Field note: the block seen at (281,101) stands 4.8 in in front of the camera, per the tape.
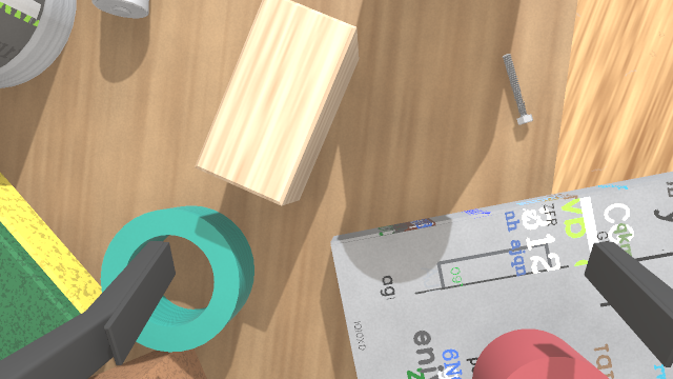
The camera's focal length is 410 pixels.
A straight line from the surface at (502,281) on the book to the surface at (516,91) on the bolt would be 2.7 in long.
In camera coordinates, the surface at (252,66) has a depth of 4.8 in.
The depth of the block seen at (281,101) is 4.8 in.
